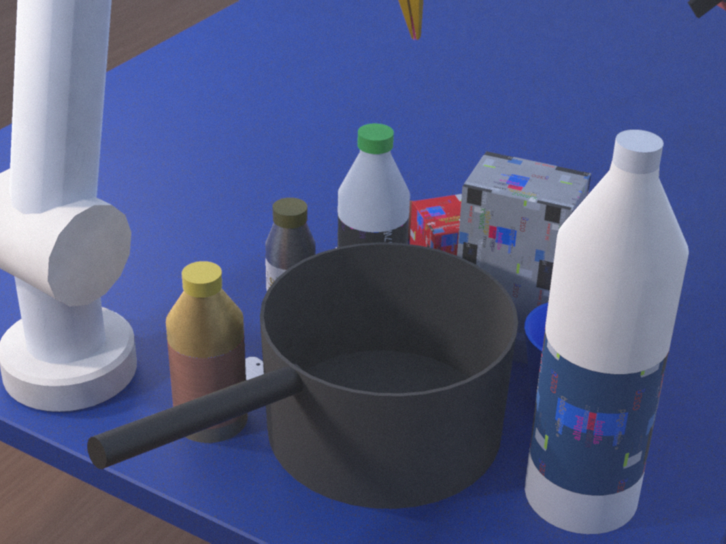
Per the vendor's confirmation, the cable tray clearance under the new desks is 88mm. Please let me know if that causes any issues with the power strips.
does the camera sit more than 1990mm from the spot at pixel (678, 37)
Nope.
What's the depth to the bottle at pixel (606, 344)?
825mm.
